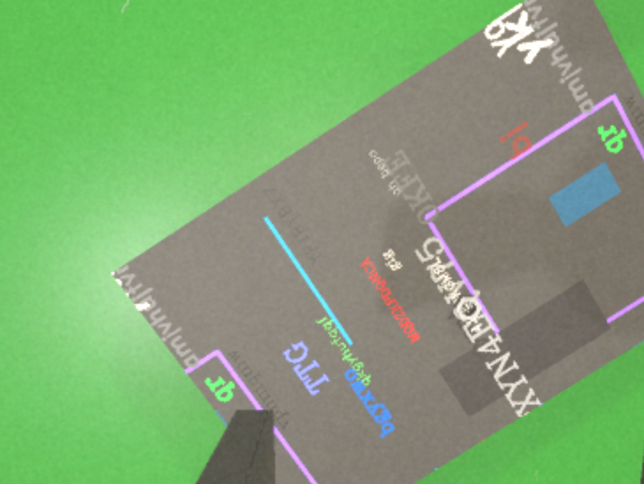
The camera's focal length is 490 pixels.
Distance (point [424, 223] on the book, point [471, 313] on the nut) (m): 0.043
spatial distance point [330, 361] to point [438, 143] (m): 0.101
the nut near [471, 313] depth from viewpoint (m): 0.201
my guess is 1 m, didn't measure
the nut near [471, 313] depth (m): 0.201
